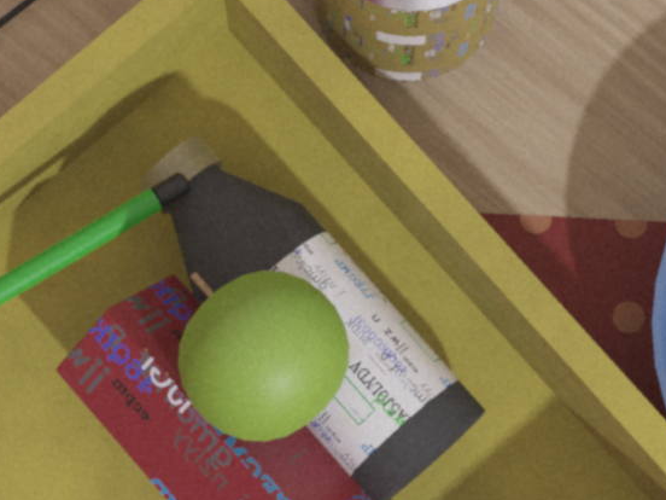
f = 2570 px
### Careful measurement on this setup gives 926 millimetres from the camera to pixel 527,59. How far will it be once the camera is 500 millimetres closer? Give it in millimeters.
426 millimetres

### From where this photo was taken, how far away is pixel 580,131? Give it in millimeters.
921 millimetres

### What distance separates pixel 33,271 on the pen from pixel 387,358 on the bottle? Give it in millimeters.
121 millimetres

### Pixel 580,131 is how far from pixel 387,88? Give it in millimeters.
71 millimetres

